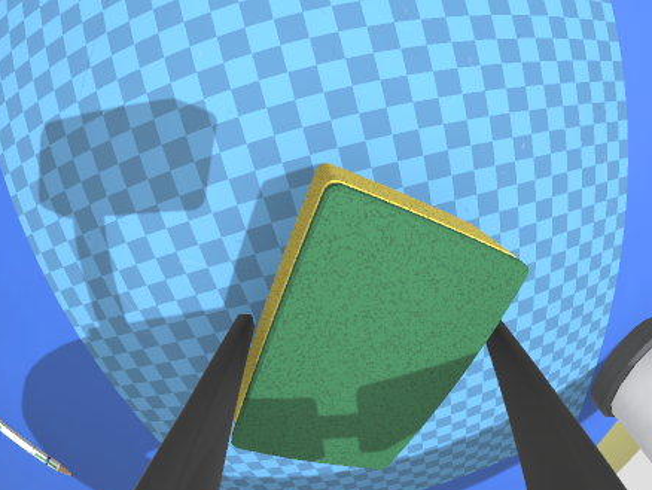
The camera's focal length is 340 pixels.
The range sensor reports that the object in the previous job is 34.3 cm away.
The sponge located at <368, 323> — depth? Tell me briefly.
Depth: 9.4 cm.
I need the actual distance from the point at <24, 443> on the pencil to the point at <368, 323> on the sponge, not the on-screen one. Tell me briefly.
It comes to 30 cm.
